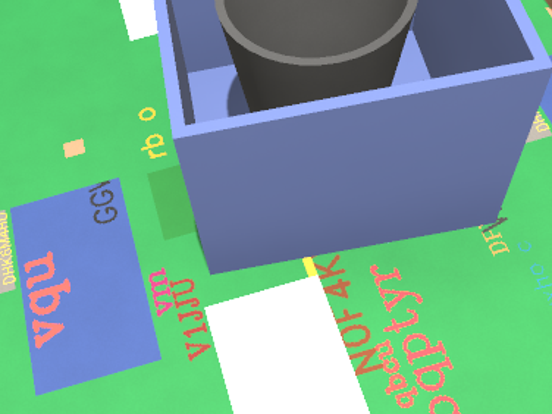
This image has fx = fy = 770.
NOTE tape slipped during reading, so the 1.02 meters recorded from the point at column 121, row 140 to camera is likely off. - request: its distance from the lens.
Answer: 0.33 meters
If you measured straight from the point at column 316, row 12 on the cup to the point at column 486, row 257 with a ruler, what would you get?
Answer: 0.11 meters
